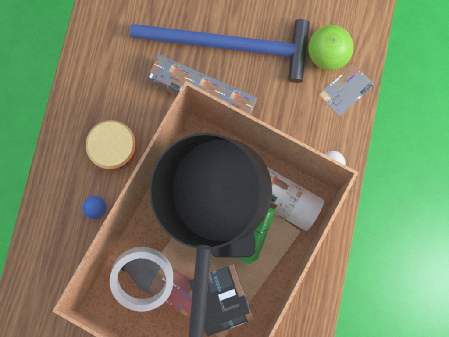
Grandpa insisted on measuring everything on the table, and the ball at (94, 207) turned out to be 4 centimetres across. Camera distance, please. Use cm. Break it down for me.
Actual size ~ 4.0 cm (as stated)
Endpoints: (86, 199), (102, 215)
Size in the image = sqrt((102 - 86)**2 + (215 - 199)**2) = 23 px
Focal length ~ 780 px
Depth = focal length * actual size / size in the image = 780 * 4.0 / 23 = 135.7 cm
